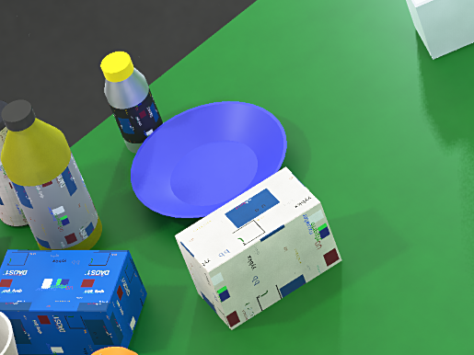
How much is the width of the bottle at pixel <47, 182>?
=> around 6cm
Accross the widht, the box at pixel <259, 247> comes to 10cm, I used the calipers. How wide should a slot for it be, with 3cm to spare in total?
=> 13cm
